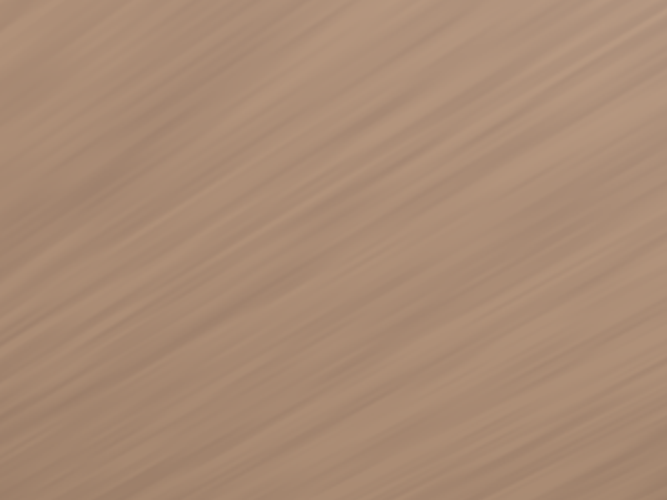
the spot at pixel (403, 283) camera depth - 13.6cm
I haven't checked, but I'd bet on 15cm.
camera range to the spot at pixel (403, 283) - 13.6cm
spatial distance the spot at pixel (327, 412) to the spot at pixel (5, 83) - 5.5cm
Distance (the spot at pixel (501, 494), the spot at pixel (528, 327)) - 2.4cm
